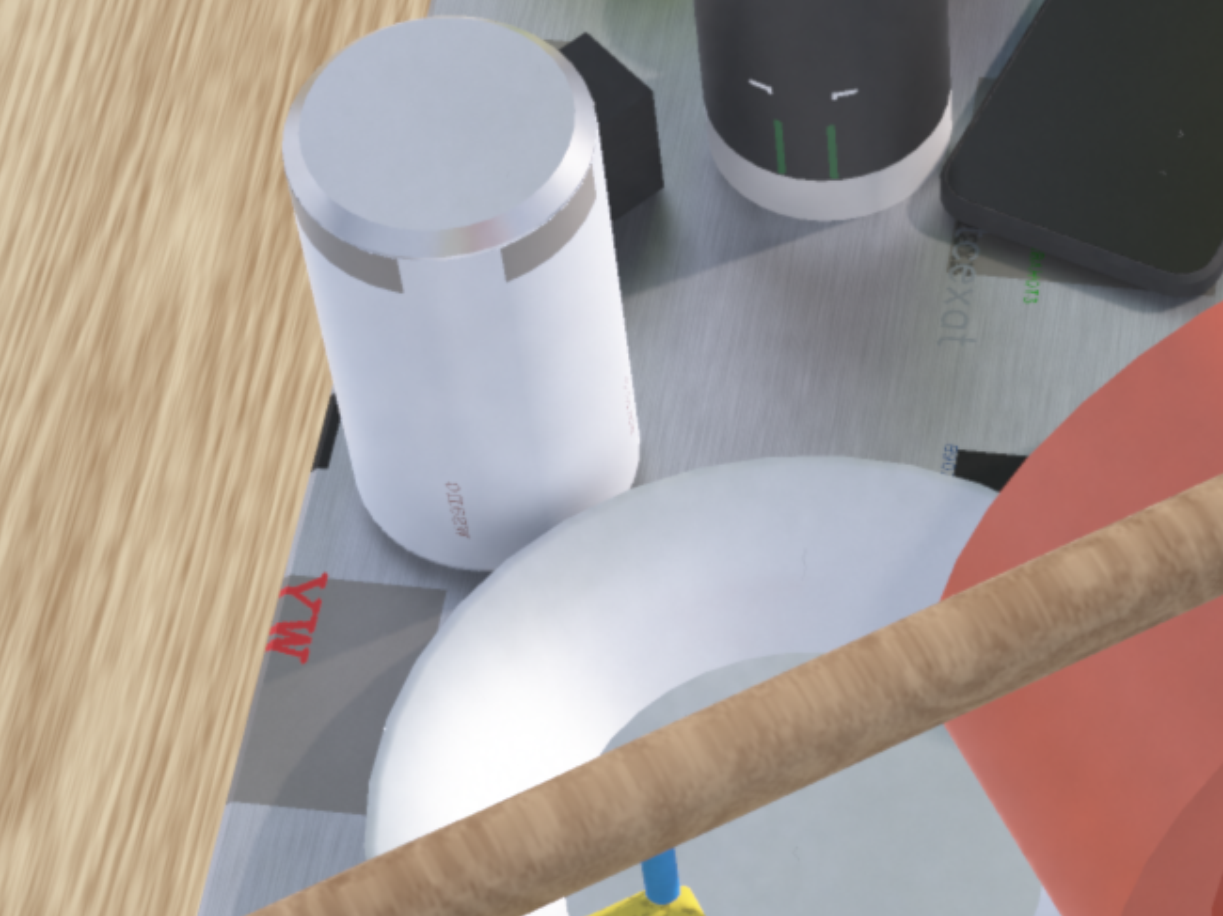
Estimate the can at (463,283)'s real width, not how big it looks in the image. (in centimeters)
6.4 cm
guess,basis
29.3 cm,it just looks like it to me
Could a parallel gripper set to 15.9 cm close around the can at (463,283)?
yep
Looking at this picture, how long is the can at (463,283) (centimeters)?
12.4 cm
